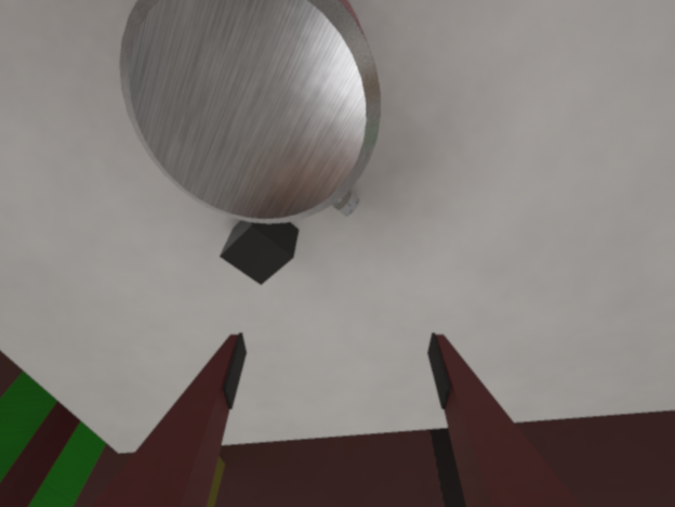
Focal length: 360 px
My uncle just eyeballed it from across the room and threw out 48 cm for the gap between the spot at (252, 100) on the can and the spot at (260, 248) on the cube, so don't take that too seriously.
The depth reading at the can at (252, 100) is 9 cm.
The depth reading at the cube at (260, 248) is 22 cm.
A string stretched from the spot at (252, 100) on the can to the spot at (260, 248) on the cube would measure 14 cm.
